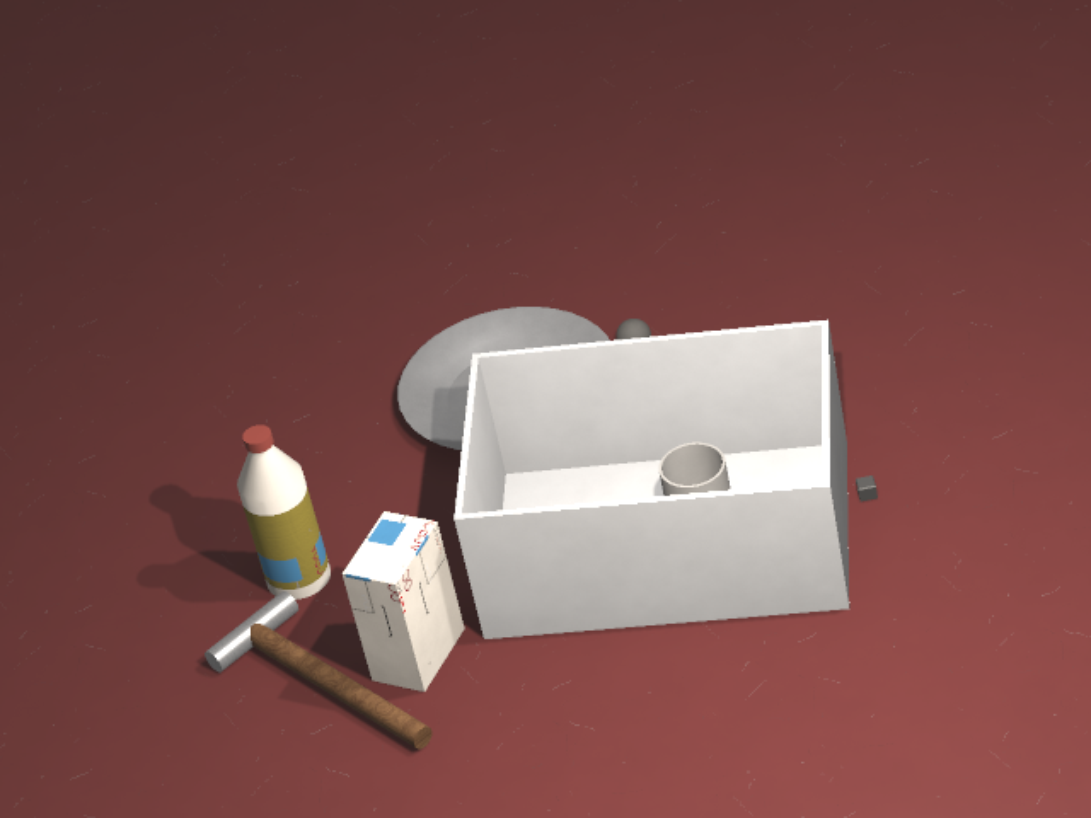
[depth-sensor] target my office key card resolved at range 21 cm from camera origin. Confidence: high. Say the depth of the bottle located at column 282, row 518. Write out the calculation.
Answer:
Physical size ~ 6.9 cm
Edge pixels: (247, 521), (311, 502)
Apparent size = sqrt((311 - 247)**2 + (521 - 502)**2) = 67 px
Focal length ~ 3490 px
Distance = focal length * physical size / apparent size = 3490 * 6.9 / 67 = 359.4 cm
